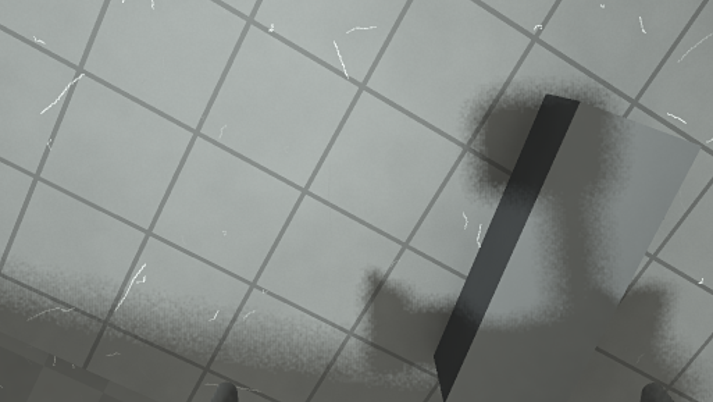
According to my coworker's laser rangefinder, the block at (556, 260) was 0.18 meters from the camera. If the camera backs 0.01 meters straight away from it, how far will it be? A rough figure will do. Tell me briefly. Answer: Going by the figure you gave, it's 0.19 meters.
